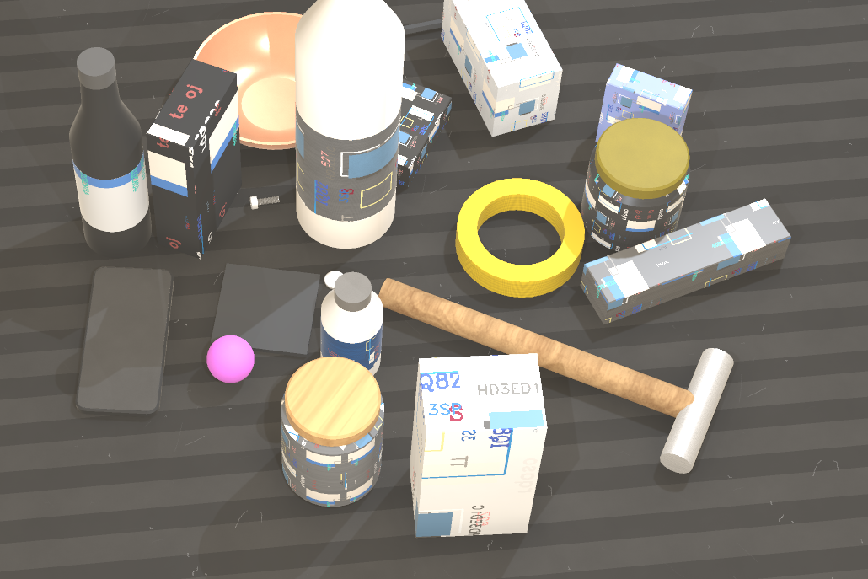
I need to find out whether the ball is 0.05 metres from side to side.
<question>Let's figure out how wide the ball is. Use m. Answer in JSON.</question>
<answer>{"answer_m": 0.04}</answer>
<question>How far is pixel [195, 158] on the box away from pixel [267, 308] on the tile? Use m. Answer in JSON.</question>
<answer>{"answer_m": 0.16}</answer>
